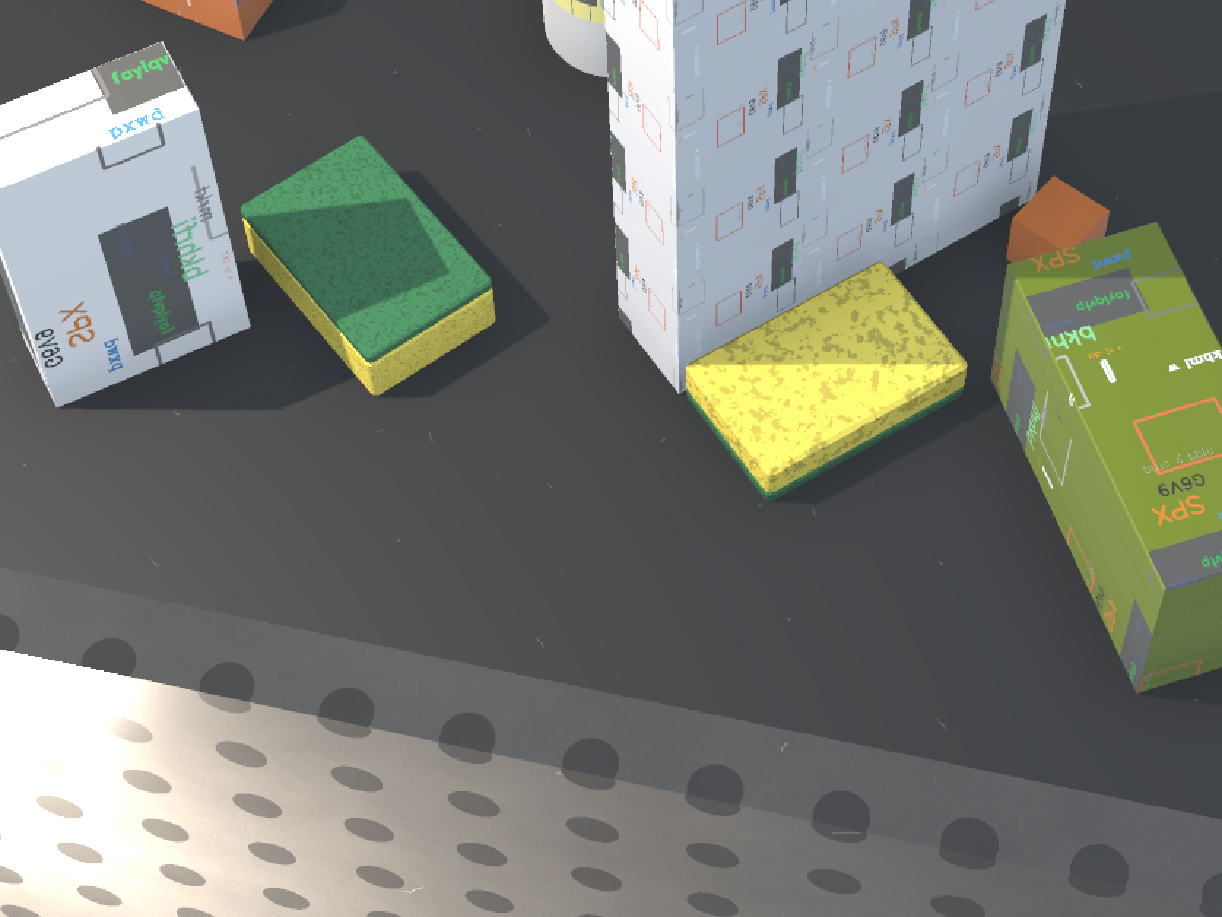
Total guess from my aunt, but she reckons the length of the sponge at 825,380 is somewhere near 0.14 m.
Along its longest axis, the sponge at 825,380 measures 0.11 m.
